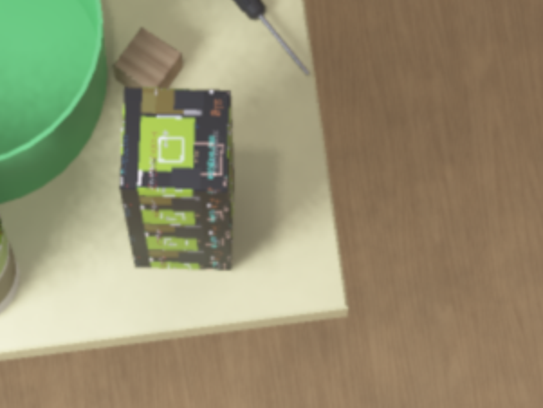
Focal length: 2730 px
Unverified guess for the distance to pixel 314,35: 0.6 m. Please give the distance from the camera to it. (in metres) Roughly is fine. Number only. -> 2.7
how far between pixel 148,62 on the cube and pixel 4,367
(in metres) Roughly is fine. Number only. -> 0.7
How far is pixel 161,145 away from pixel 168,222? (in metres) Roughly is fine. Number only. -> 0.1
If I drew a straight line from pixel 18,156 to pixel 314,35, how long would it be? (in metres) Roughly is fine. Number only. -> 0.9
